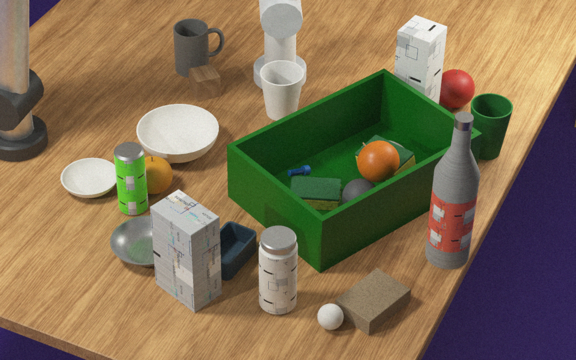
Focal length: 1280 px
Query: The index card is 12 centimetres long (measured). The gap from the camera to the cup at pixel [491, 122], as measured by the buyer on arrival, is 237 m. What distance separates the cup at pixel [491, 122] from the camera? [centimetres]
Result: It looks closer to 237 centimetres, so I'd double-check that 237 m.
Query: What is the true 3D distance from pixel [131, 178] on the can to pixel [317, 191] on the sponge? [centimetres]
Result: roughly 34 centimetres
